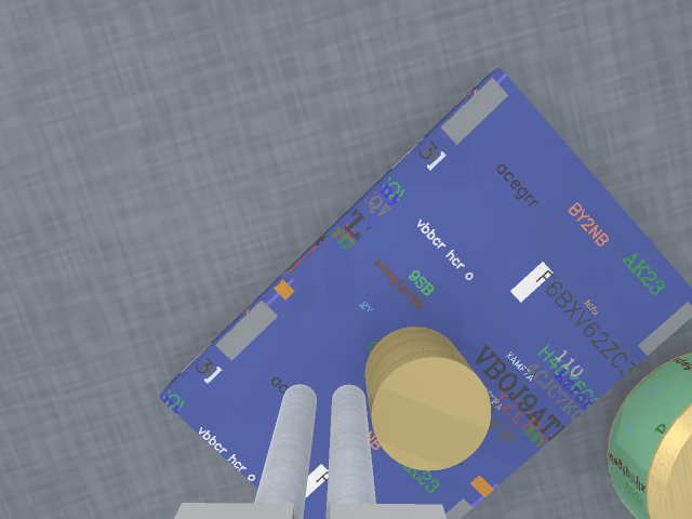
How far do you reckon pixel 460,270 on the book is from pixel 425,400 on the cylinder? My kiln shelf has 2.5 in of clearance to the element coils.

2.1 in

